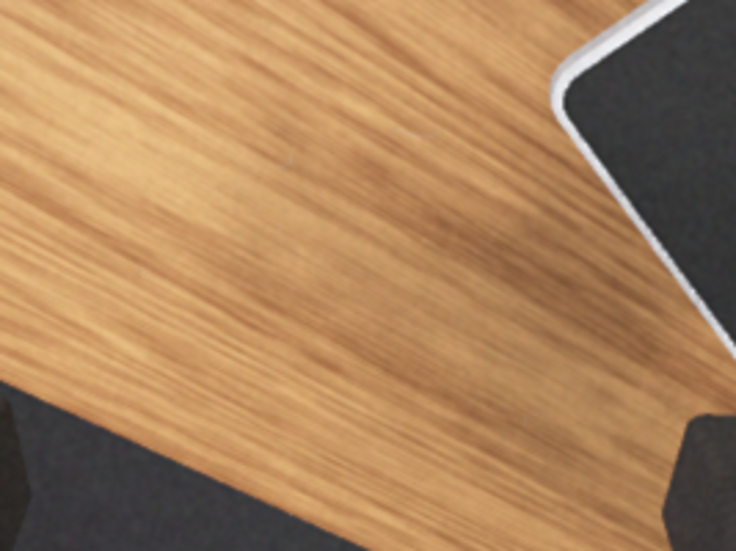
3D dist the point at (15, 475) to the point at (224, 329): 7.7 in
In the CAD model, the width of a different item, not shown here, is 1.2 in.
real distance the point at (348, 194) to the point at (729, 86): 3.7 in
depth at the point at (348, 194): 10.8 in
